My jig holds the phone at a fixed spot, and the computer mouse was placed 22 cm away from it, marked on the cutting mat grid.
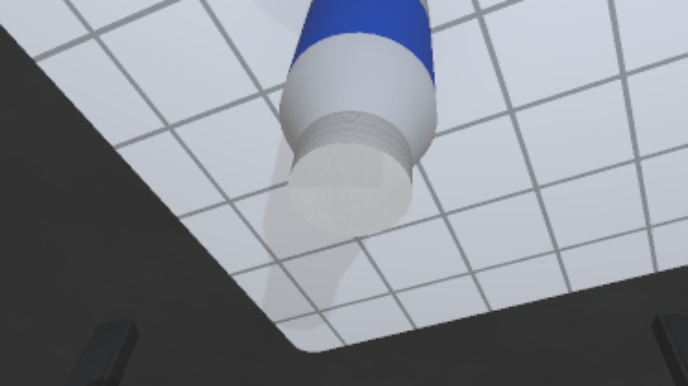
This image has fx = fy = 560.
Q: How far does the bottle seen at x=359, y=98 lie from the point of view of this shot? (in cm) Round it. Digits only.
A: 14
